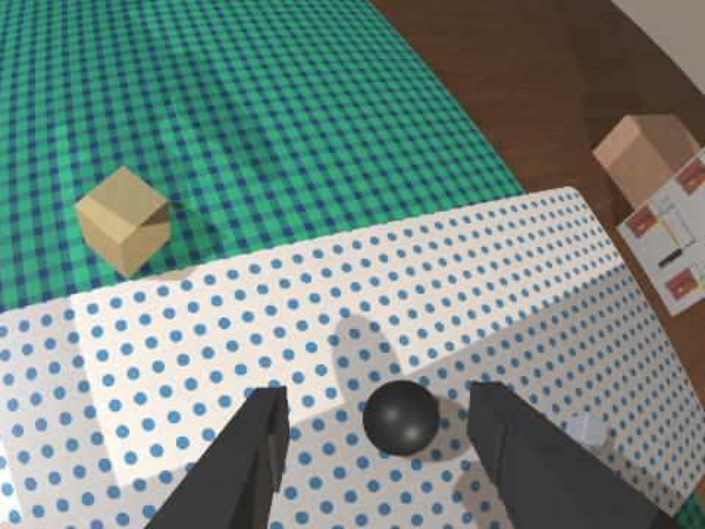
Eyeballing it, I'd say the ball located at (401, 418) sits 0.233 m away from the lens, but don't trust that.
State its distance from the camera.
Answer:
0.208 m
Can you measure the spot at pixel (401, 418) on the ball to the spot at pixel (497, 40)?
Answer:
2.2 m
